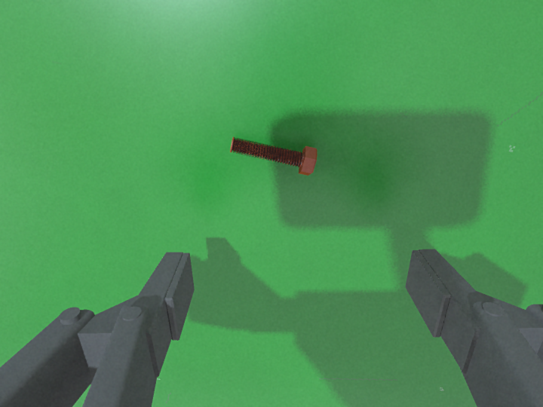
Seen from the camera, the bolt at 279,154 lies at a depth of 12.4 cm.
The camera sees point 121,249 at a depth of 15 cm.
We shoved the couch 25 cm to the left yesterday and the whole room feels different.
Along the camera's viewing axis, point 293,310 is 16.5 cm out.
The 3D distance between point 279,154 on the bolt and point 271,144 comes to 0.8 cm.
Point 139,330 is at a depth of 8 cm.
